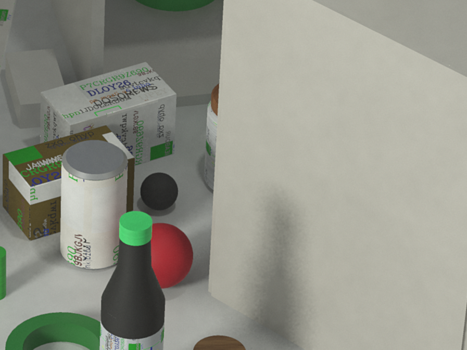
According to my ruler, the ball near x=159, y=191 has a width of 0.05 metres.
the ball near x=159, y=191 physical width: 0.05 metres
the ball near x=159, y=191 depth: 3.94 metres
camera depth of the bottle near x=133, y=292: 3.49 metres
